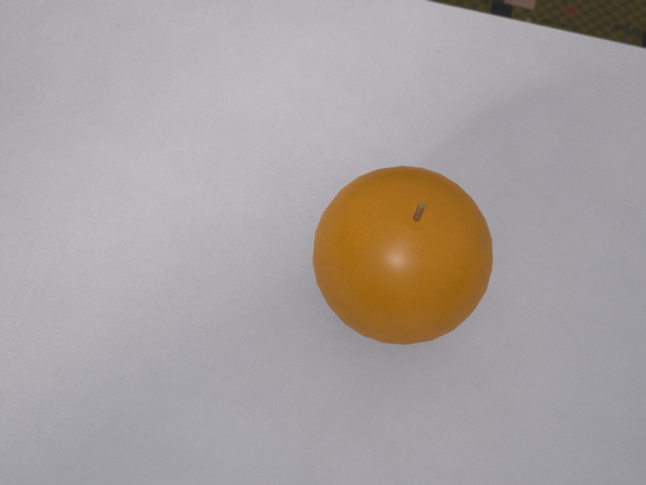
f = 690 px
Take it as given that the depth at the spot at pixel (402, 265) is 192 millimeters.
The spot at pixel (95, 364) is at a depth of 225 millimeters.
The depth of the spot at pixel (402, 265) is 192 millimeters.
